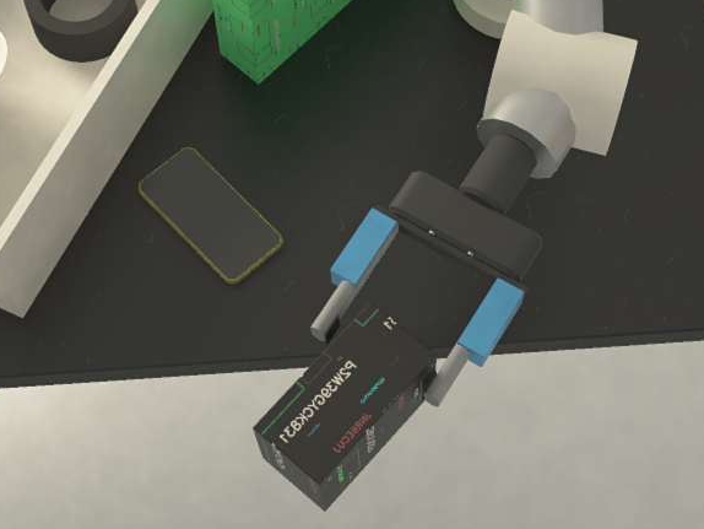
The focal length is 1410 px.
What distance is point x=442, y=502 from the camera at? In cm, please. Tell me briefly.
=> Roughly 208.7 cm from the viewpoint.
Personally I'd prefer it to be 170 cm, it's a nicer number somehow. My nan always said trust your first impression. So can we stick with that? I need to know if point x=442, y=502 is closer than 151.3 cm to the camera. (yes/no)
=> No
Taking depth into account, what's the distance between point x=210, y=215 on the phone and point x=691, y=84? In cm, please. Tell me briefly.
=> Straight line: 49.5 cm.
